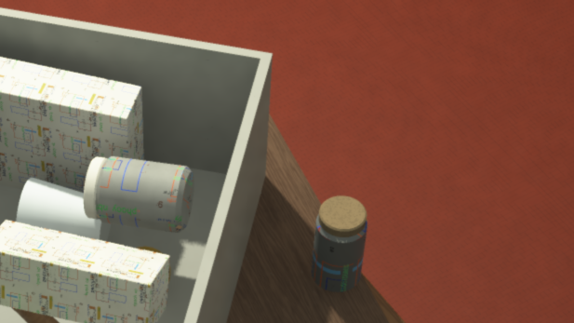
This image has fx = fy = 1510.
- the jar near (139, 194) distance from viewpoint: 1.8 meters
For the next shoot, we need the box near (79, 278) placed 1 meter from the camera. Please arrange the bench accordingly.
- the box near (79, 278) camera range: 1.6 meters
